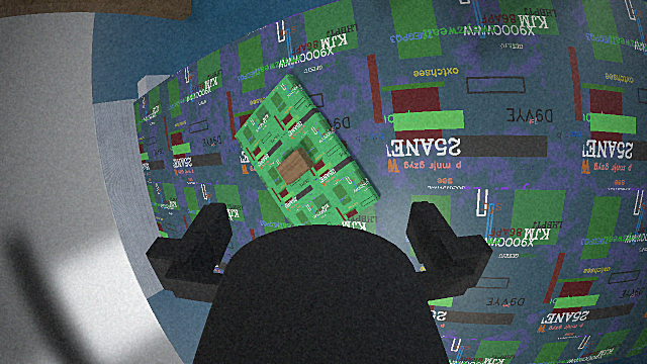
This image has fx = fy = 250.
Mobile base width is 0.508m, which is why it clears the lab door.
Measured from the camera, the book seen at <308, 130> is 0.331m away.
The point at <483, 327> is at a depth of 0.289m.
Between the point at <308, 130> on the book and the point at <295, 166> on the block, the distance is 0.05m.
